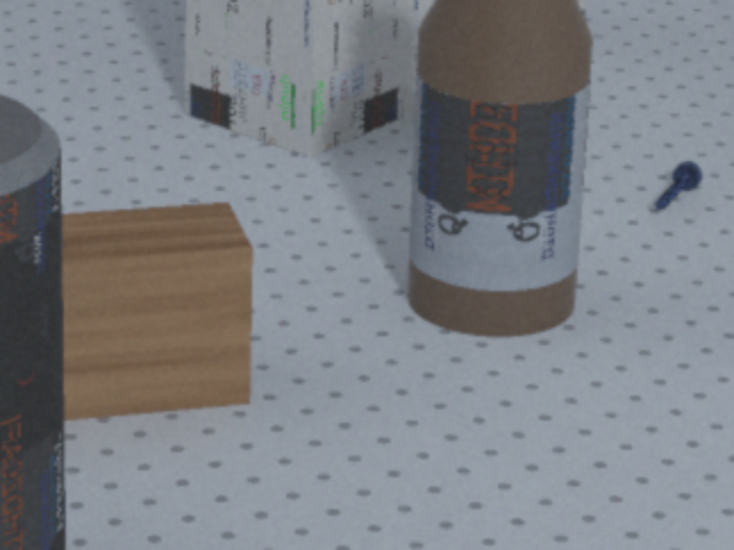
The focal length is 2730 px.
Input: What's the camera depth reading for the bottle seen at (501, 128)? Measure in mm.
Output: About 768 mm.
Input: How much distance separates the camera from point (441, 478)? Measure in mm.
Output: About 717 mm.
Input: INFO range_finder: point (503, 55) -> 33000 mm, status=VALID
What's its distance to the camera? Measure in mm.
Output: I think there's been a mix-up: it looks like 760 mm, not 33000 mm.
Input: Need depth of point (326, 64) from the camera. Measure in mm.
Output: About 906 mm.
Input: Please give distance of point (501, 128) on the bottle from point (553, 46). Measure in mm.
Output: About 27 mm.
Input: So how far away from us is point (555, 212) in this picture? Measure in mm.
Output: About 785 mm.
